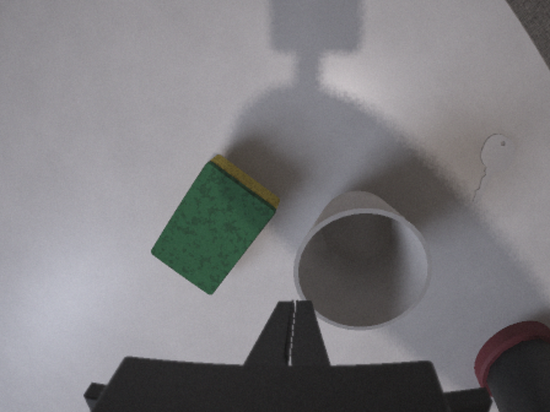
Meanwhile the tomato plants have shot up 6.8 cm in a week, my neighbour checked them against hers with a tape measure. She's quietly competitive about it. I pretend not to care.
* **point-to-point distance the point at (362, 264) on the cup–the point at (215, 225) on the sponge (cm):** 11.7
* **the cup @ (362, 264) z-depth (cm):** 30.4
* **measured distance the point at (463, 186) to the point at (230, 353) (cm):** 25.9
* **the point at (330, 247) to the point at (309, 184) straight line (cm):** 5.2
